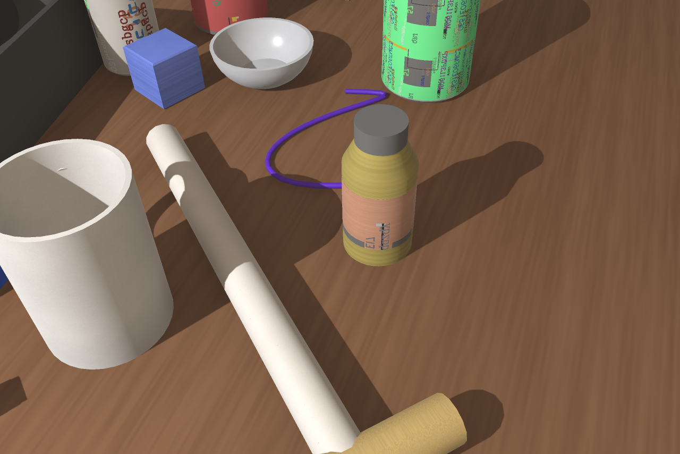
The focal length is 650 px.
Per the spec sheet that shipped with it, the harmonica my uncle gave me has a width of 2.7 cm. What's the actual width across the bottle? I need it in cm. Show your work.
Distance ≈ 37.3 cm
Endpoints: (341, 185), (416, 185)
Apparent span = 416 - 341 = 75 px
Physical span = distance * apparent span / focal length = 37.3 * 75 / 650 = 4.3 cm
